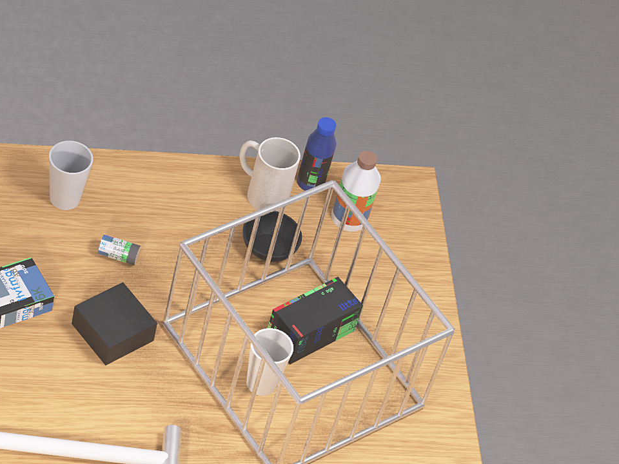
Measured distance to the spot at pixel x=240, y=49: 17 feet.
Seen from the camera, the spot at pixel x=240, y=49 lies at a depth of 17 feet.
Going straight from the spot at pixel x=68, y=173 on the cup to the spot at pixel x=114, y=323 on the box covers 0.9 feet.
